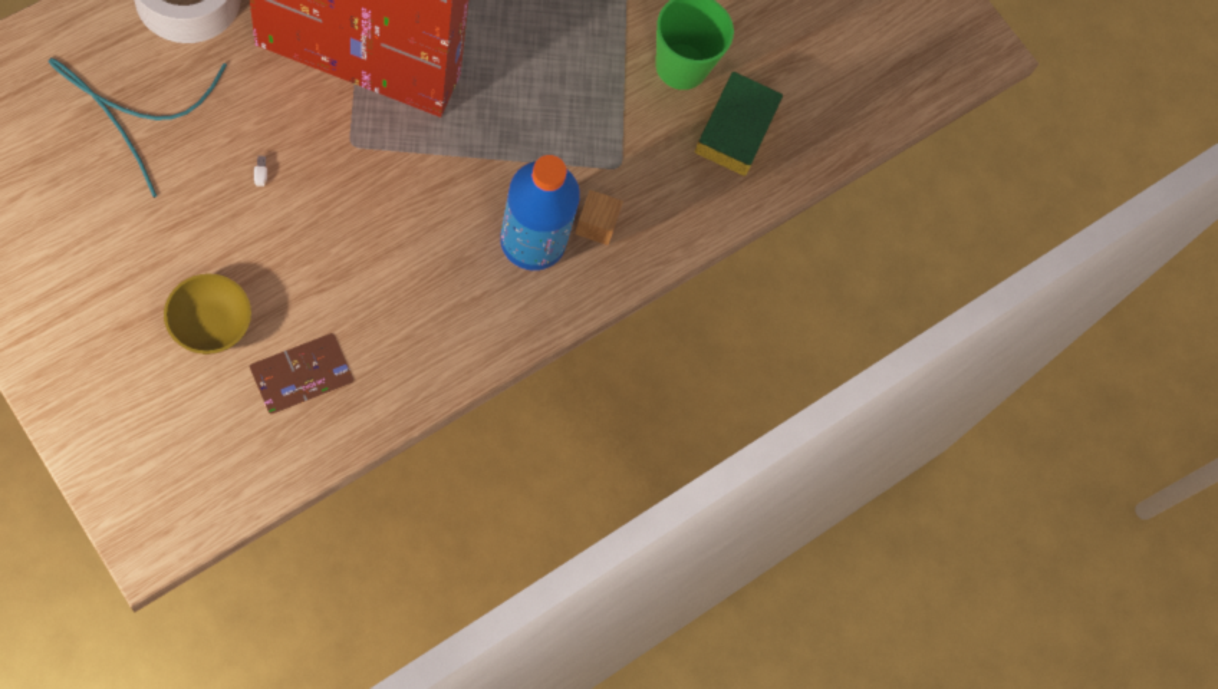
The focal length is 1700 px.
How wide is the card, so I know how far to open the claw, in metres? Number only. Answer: 0.05
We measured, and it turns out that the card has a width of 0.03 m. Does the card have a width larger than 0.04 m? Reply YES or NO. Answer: NO
